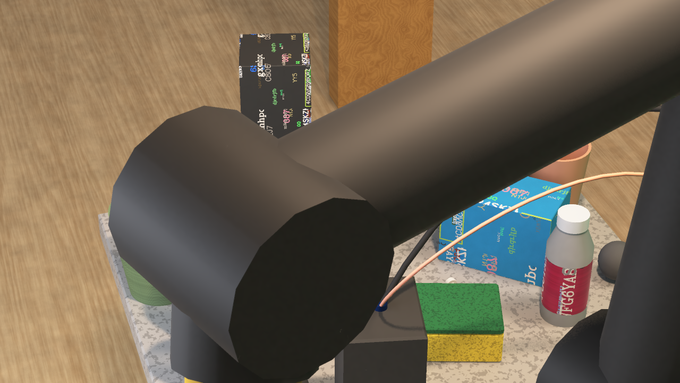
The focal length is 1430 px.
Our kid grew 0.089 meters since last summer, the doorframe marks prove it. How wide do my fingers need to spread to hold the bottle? About 0.04 meters
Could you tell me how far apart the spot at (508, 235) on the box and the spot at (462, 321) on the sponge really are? About 0.13 meters
